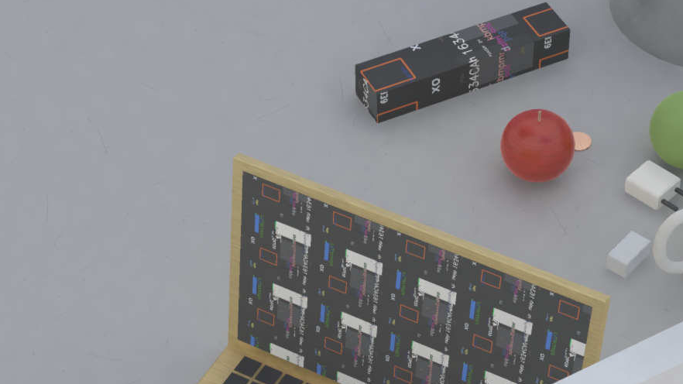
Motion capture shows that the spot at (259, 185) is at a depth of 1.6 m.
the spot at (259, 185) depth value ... 1.6 m.
